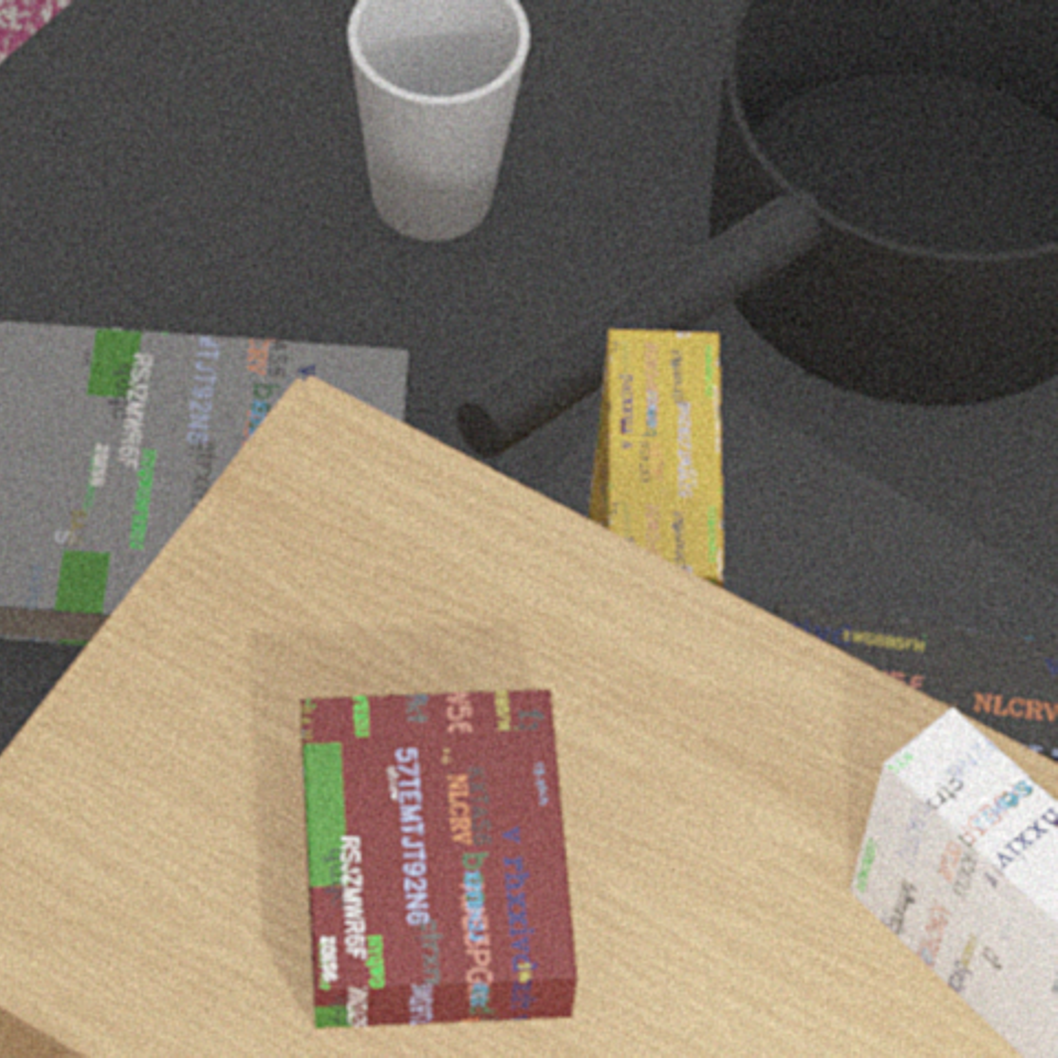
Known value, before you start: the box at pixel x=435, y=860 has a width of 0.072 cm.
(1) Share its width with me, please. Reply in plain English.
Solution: Roughly 0.072 meters. The 0.072 cm figure must have the wrong number or unit.
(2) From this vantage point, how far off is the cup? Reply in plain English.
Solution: 1.343 meters.
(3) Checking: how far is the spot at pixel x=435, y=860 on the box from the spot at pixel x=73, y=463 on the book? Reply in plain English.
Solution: Straight line: 0.37 meters.
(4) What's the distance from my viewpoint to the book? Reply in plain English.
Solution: I'd say 1.321 meters.
